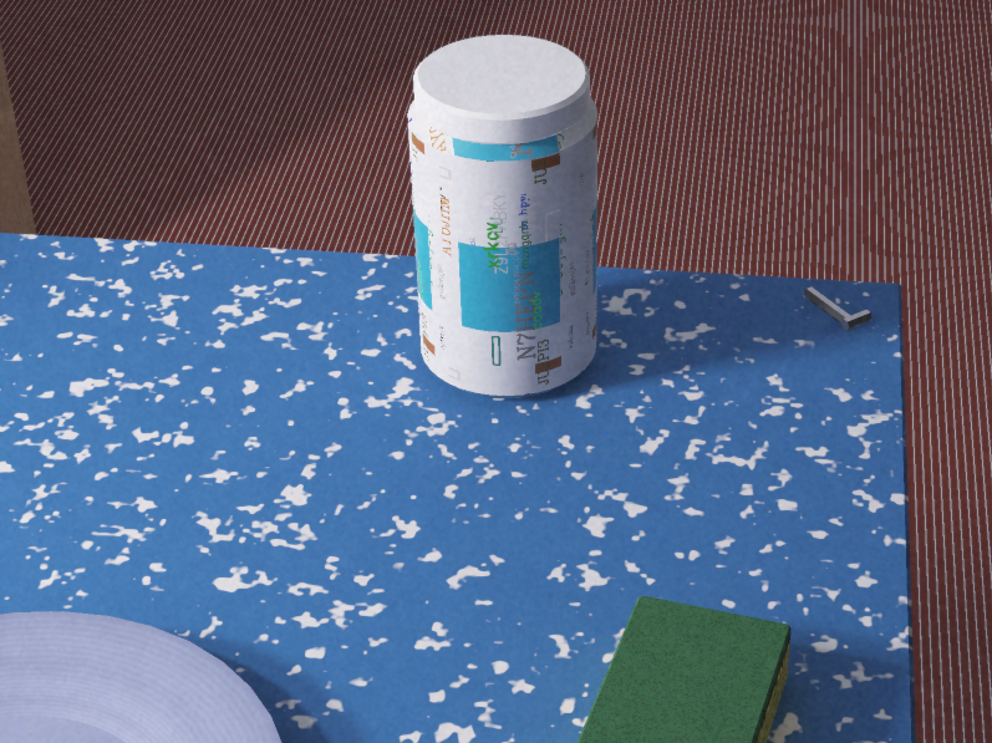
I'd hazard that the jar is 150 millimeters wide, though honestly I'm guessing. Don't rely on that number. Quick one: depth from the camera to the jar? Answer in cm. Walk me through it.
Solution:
Real size ≈ 8.2 cm
Edge pixels: (413, 216), (596, 216)
Size in pixels = 596 - 413 = 183 px
Focal length ≈ 2100 px
Depth = focal length × real size / size in pixels = 2100 × 8.2 / 183 = 94.1 cm
